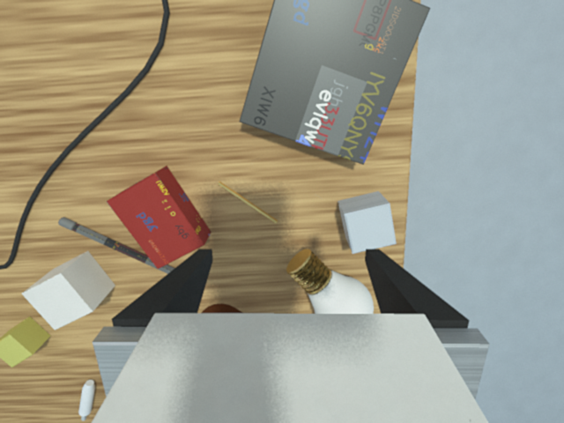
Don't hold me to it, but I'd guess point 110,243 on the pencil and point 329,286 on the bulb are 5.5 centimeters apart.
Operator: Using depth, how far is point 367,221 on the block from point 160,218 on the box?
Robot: 14.9 centimeters
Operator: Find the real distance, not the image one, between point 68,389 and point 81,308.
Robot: 14.1 centimeters
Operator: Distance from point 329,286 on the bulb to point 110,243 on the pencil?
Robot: 17.8 centimeters
